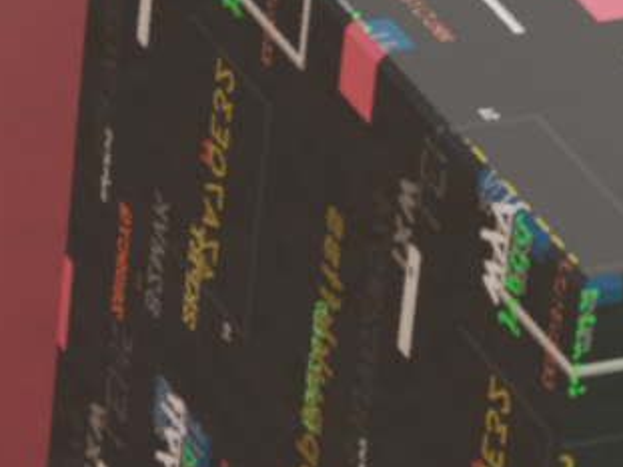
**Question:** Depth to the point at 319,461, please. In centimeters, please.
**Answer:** 59.9 centimeters.

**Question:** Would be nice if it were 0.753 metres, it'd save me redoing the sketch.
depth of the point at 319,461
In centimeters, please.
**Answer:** 59.9 centimeters.

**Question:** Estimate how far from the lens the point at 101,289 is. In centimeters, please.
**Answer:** 63.8 centimeters.

